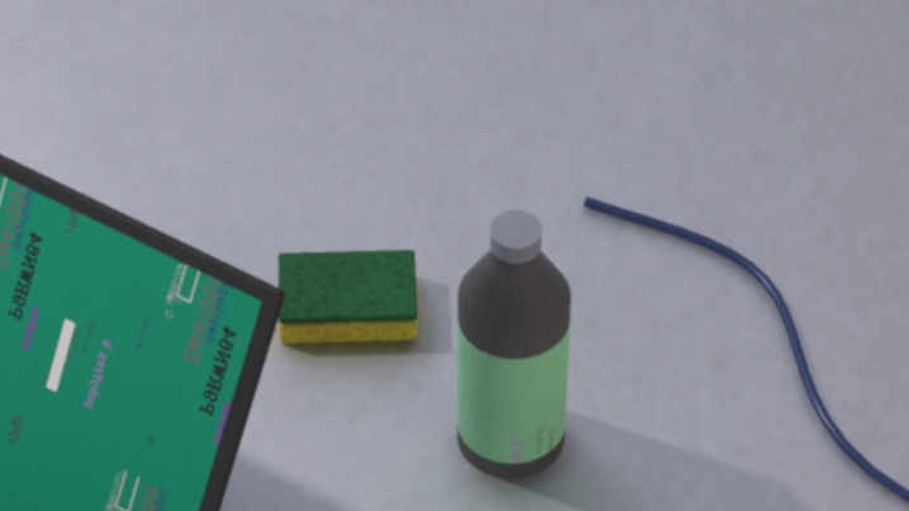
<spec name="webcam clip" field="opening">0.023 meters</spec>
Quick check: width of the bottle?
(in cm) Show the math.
Depth ≈ 202.2 cm
Endpoints: (457, 342), (567, 346)
Size in the image = √((567 - 457)² + (346 - 342)²) = 110 px
Focal length ≈ 3400 px
Real size = depth · size in the image / focal length = 202.2 · 110 / 3400 = 6.5 cm
